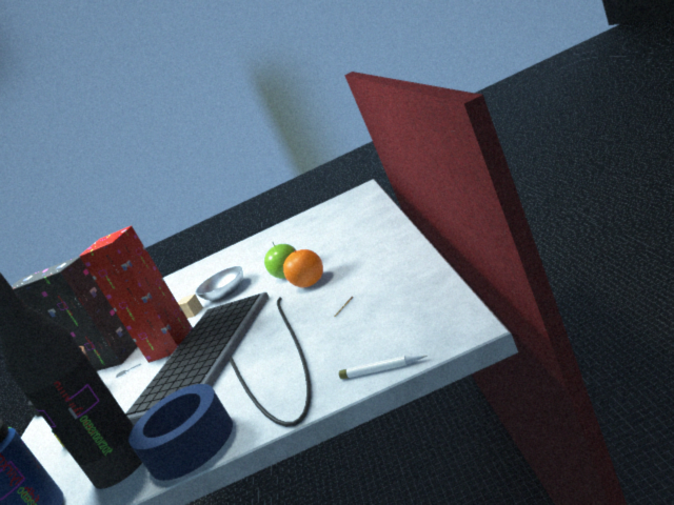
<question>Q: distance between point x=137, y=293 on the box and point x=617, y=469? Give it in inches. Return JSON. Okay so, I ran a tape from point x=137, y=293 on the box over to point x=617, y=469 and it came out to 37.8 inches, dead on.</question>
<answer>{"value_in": 37.8}</answer>
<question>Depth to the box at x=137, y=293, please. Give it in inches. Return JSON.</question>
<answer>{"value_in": 36.2}</answer>
